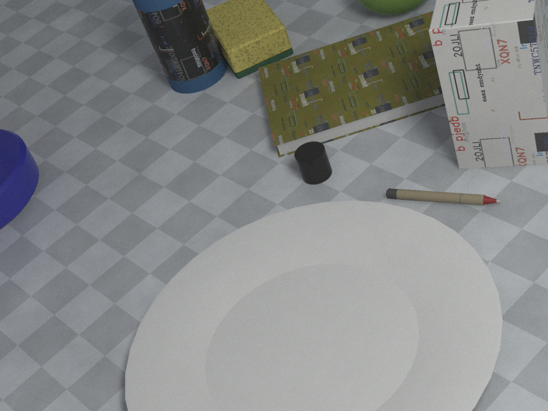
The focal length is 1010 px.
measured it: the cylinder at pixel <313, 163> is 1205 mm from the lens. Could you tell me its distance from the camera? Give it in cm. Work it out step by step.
Distance from the camera ≈ 120.5 cm (as stated)
So the depth is 120.5 cm.
